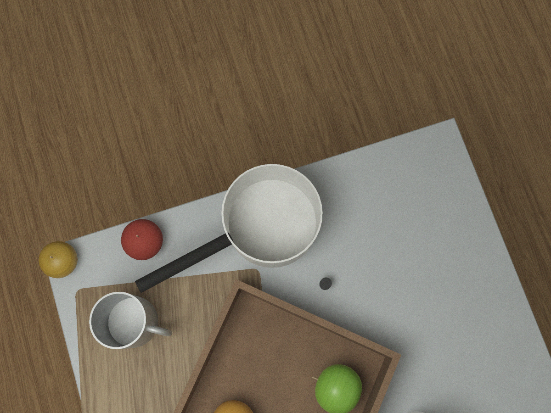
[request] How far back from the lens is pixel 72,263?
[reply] 113 centimeters
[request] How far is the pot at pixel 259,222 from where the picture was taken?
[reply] 118.2 centimeters
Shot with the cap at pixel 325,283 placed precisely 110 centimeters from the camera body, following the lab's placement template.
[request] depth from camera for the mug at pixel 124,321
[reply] 110.4 centimeters
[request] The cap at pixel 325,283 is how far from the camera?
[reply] 110 centimeters
